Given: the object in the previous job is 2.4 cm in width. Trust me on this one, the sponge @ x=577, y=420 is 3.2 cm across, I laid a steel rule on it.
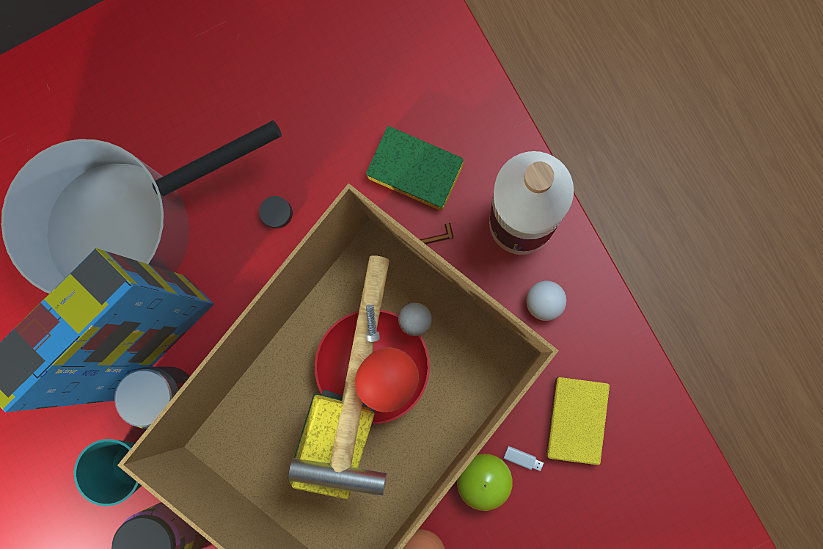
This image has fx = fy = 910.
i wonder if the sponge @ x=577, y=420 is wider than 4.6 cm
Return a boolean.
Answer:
False
